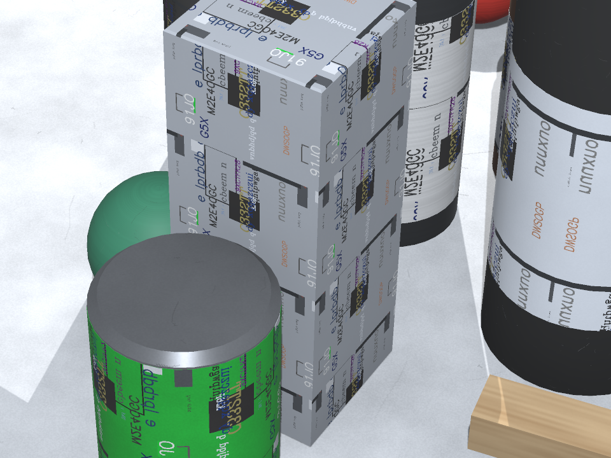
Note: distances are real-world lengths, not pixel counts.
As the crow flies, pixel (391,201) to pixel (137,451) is 149mm.
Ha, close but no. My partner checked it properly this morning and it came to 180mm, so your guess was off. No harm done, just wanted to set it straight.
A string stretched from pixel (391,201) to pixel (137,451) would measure 180mm.
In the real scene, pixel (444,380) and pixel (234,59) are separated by 255mm, point to point.
